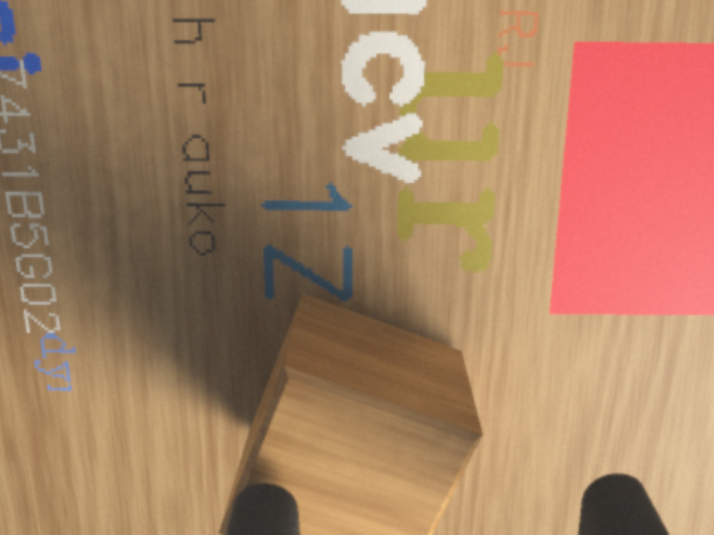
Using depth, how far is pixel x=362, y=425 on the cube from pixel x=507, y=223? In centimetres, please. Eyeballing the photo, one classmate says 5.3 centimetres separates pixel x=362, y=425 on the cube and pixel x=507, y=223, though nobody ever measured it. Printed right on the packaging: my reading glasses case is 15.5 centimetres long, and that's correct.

roughly 5 centimetres

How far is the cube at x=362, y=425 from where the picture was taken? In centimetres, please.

roughly 11.8 centimetres

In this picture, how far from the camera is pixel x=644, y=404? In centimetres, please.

roughly 15.4 centimetres

